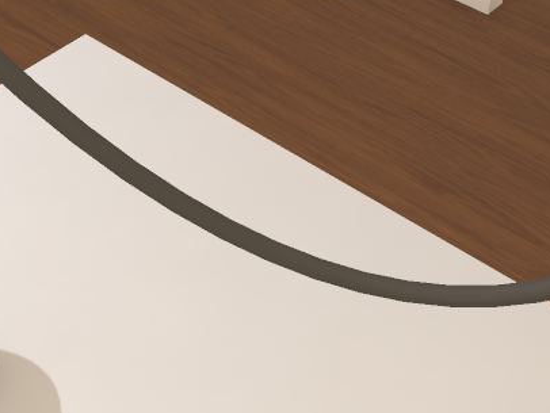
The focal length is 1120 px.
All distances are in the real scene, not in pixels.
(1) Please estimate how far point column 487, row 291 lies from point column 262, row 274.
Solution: 22.2 cm
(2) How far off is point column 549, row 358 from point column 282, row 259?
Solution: 22.3 cm
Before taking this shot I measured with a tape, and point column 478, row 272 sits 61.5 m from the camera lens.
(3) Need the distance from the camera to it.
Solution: That 61.5 m doesn't fit this picture. I'd estimate 61.5 cm.
